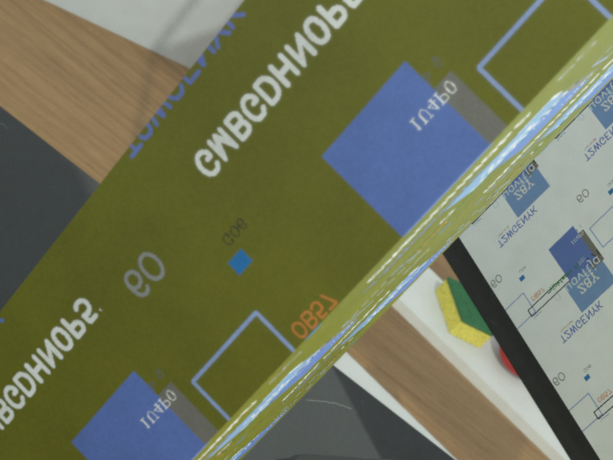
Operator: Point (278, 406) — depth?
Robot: 0.42 m
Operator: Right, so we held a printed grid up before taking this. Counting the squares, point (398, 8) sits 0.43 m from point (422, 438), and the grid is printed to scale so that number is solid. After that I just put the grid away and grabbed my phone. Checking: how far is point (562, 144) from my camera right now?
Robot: 0.567 m
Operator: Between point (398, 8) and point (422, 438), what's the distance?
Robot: 0.43 m
